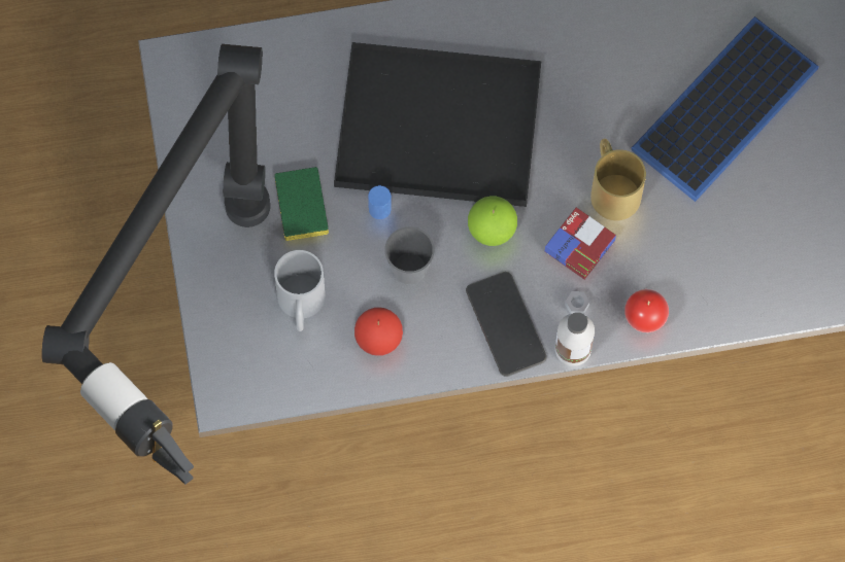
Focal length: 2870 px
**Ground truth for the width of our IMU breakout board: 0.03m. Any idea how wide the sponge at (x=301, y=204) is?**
0.07m

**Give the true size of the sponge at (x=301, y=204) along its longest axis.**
It's about 0.11m long.

